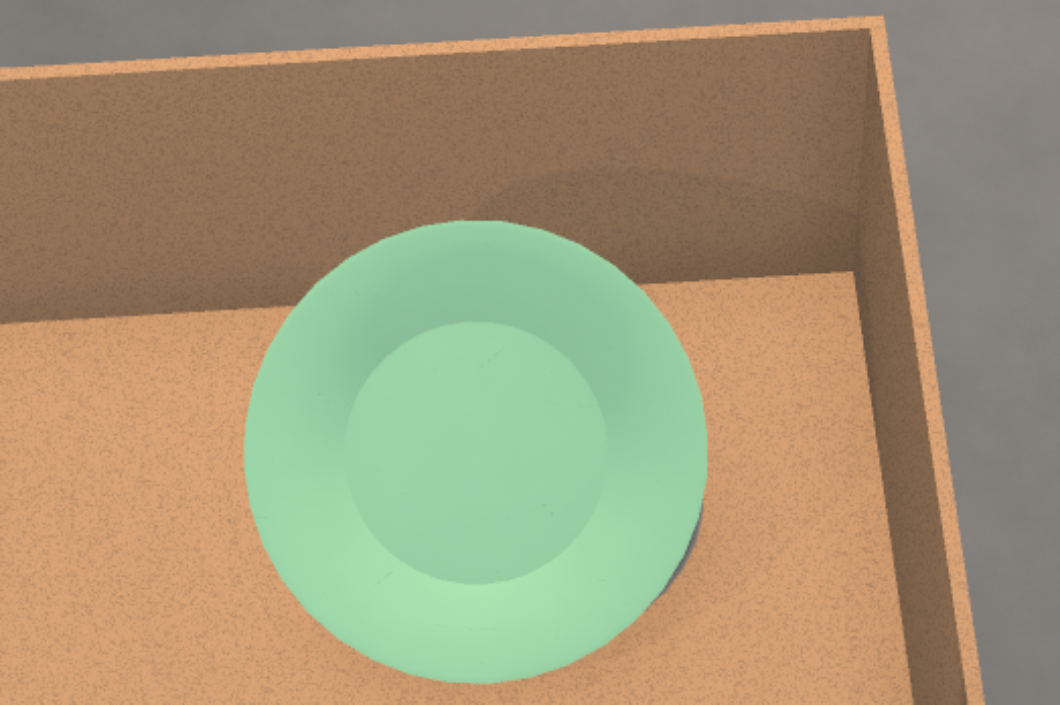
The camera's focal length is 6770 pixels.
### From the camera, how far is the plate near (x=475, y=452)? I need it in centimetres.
around 290 cm

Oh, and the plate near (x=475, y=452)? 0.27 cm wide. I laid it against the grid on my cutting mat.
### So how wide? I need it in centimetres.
About 20 cm, going by the photo. Is 0.27 cm a typo?

